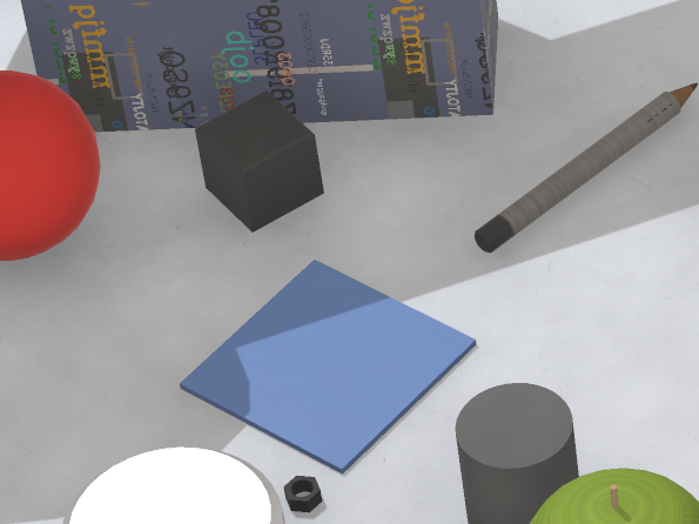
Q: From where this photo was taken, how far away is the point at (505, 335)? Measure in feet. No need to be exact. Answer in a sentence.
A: The camera sees the point at (505, 335) at a depth of 6 feet.
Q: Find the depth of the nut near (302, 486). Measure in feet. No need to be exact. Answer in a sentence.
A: The z-distance from the camera to the nut near (302, 486) is 5 feet.
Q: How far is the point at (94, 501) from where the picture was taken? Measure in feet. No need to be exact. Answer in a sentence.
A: The camera sees the point at (94, 501) at a depth of 5 feet.
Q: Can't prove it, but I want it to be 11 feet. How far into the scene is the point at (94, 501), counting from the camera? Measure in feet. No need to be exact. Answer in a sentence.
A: The z-distance from the camera to the point at (94, 501) is 5 feet.
